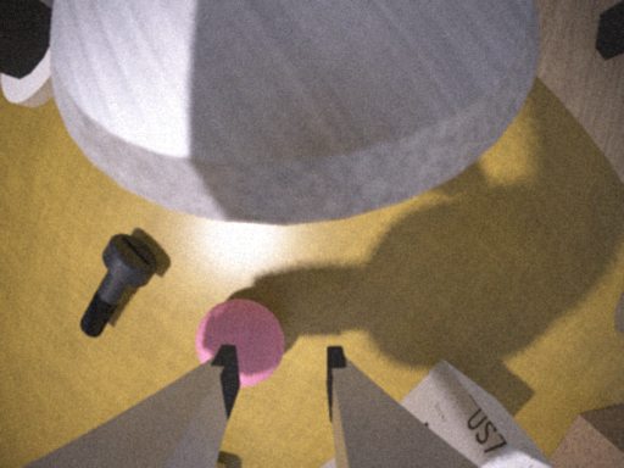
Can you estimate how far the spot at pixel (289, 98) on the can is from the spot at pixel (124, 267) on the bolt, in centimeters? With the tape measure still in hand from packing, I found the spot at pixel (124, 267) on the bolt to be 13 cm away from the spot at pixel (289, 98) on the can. I'll go with the given 13 centimetres.
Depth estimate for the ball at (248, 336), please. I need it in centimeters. Depth: 11 centimetres.
